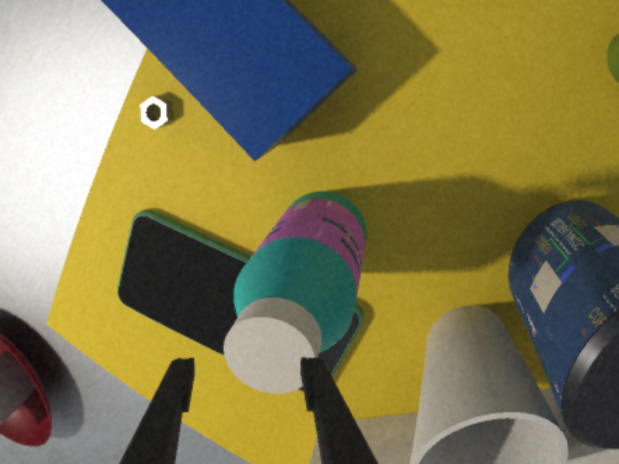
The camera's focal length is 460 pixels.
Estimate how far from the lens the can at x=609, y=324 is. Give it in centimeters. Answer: In camera coordinates, the can at x=609, y=324 has a depth of 12.8cm.
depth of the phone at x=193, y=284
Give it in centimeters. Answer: The phone at x=193, y=284 is at a depth of 26.7cm.
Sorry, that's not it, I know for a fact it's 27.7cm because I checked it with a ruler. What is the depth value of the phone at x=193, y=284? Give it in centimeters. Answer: The depth of the phone at x=193, y=284 is 27.7cm.
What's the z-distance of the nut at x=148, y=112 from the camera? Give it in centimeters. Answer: Along the camera's viewing axis, the nut at x=148, y=112 is 24.8cm out.
